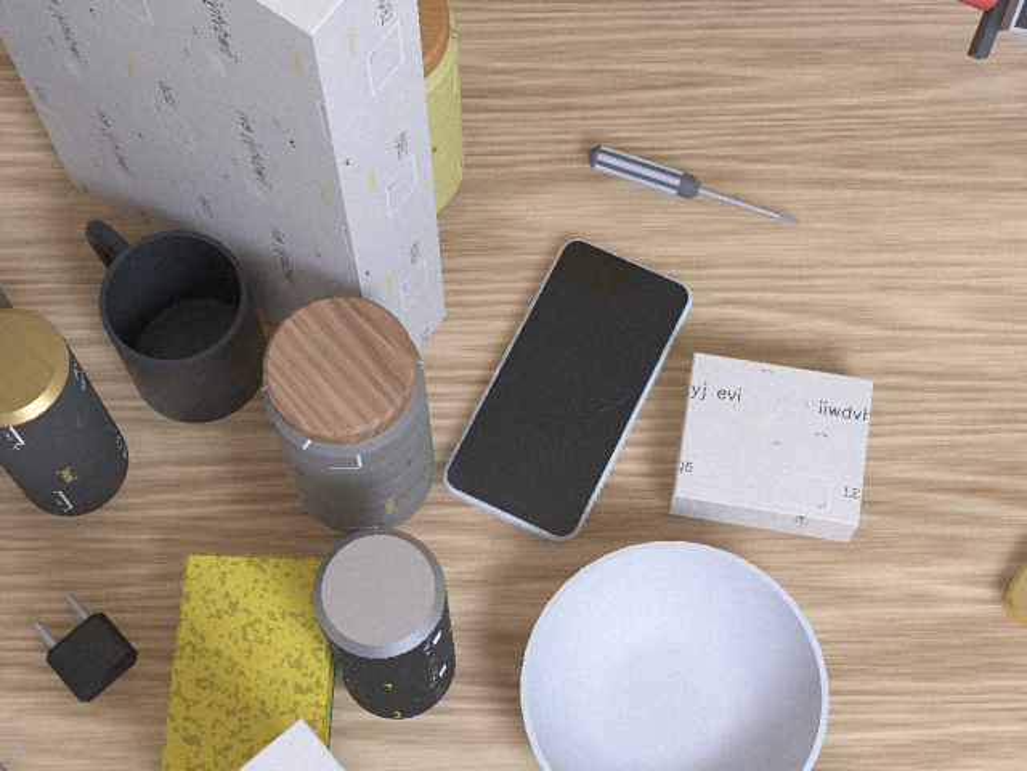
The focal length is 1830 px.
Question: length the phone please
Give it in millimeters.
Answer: My estimate is 147 millimetres.

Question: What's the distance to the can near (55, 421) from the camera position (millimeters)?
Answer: About 767 millimetres from the camera.

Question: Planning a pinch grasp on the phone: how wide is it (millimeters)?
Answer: Close to 71 millimetres.

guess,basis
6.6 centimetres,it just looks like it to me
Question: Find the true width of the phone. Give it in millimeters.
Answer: Just about 71 millimetres.

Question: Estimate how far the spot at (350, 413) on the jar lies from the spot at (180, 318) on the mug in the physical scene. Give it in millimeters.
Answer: About 195 millimetres.

